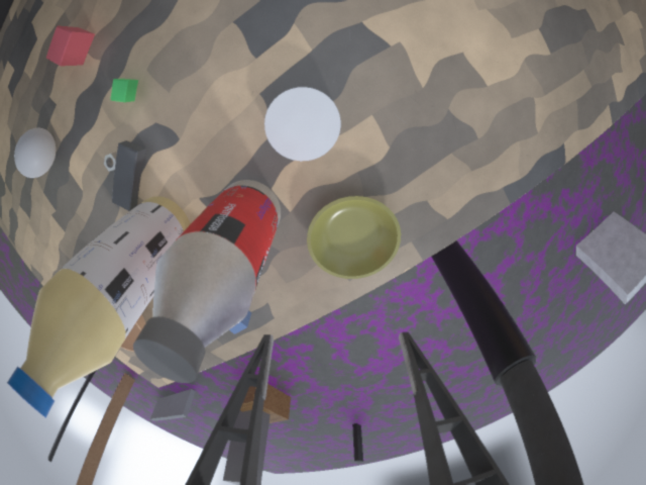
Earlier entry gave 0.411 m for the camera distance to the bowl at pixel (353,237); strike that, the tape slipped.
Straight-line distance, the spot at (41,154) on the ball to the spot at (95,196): 0.084 m.
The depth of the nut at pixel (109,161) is 0.189 m.
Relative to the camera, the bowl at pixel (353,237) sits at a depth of 0.228 m.
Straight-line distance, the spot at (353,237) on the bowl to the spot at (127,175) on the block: 0.213 m.
